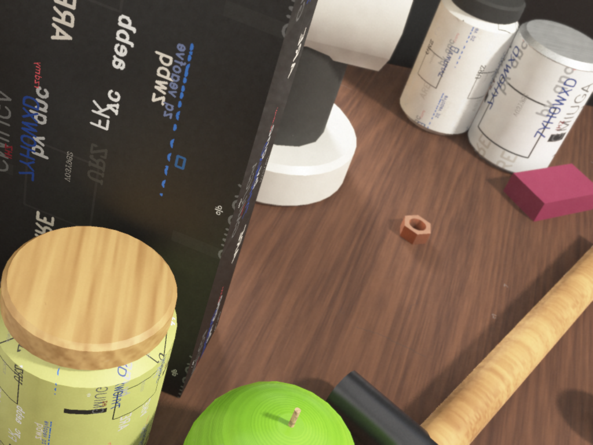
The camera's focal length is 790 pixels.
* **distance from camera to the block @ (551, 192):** 62.1 centimeters
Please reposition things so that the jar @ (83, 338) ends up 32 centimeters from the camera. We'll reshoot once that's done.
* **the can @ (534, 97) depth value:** 61.5 centimeters
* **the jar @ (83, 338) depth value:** 29.1 centimeters
